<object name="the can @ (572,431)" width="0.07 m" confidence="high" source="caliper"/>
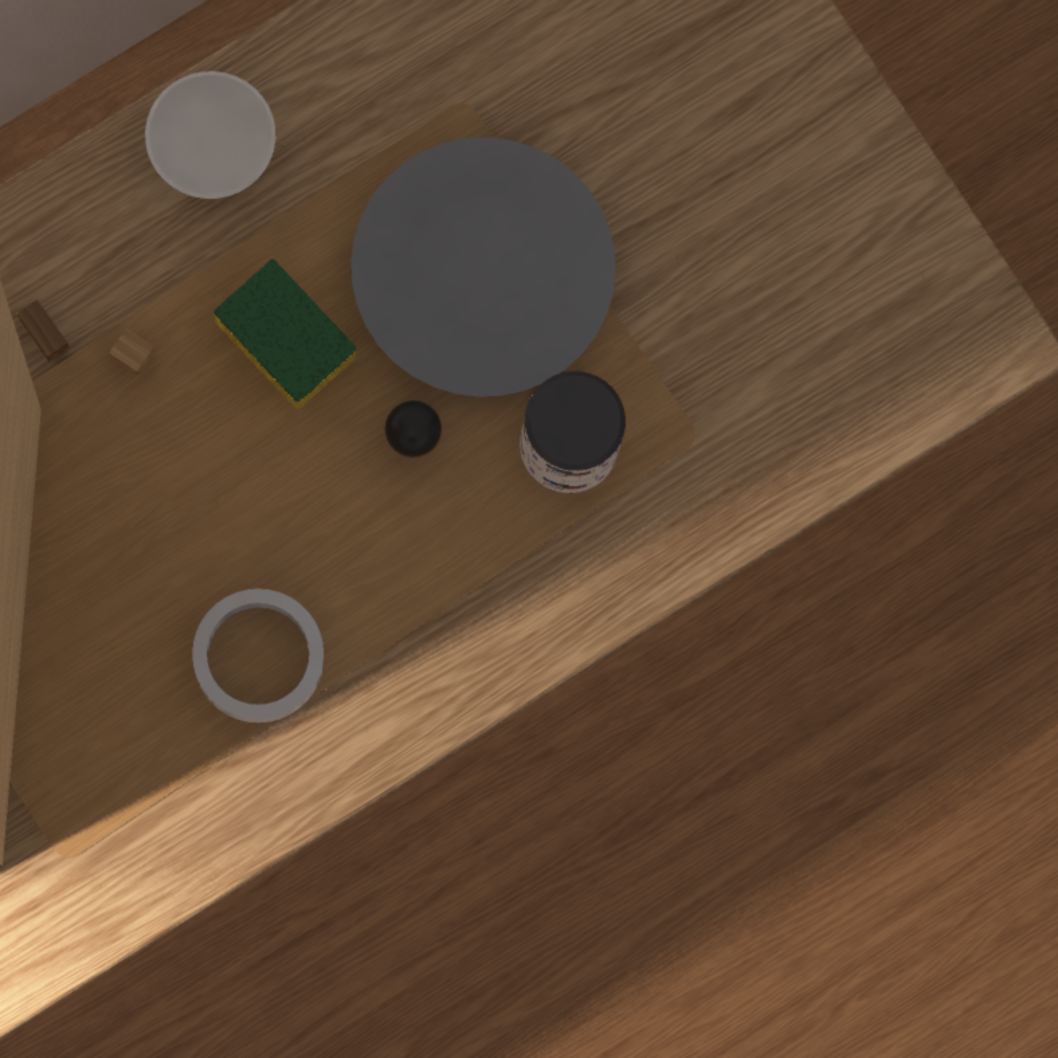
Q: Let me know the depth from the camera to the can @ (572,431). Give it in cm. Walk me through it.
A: Real size ≈ 7.0 cm, as given
Opposite edges: (524, 422), (620, 441)
Size in the image = √((620 − 524)² + (441 − 422)²) = 98 px
Focal length ≈ 5190 px
Depth = focal length × real size / size in the image = 5190 × 7.0 / 98 = 370.7 cm
